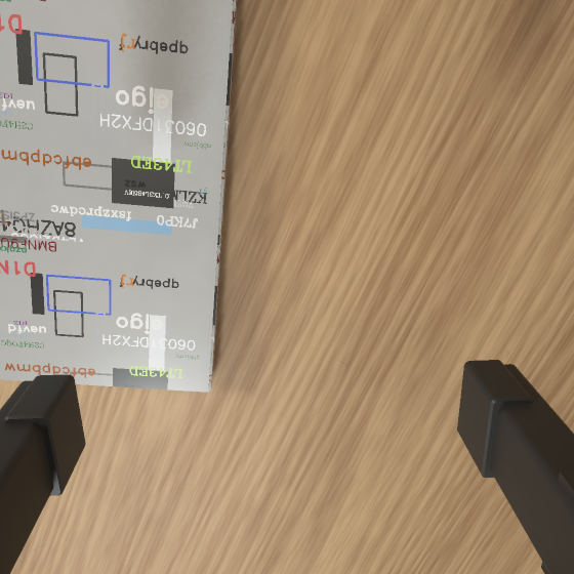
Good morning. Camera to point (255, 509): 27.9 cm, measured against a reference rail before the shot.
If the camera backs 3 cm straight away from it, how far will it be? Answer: 30.9 cm
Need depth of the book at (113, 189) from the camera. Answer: Roughly 20.6 cm
